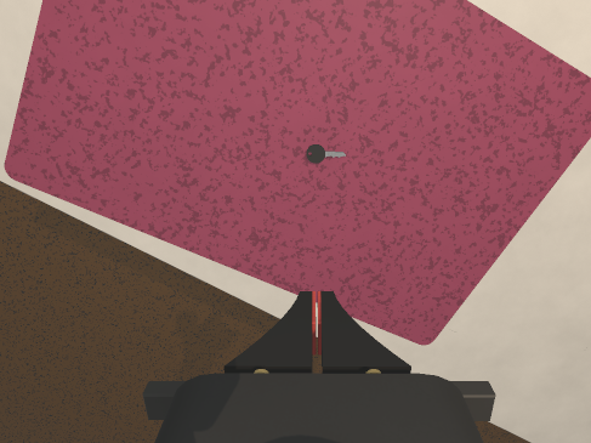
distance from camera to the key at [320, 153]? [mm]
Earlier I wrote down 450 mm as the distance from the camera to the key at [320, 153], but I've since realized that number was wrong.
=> 391 mm
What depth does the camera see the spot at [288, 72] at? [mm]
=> 360 mm
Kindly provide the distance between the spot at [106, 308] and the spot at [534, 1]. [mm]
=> 1733 mm
